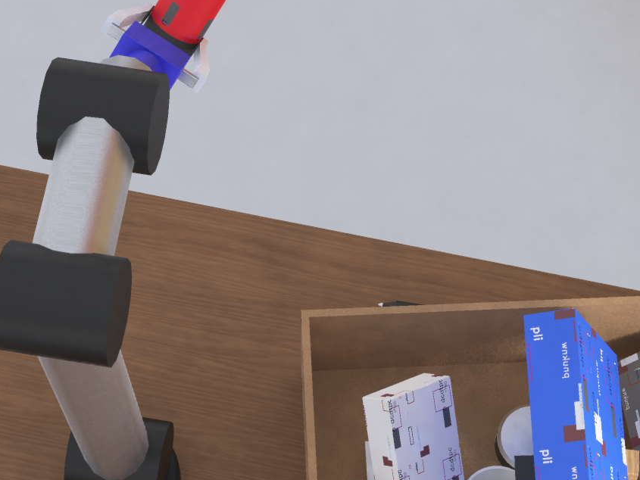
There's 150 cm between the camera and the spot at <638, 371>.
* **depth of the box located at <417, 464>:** 139 cm
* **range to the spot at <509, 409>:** 156 cm
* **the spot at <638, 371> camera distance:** 150 cm
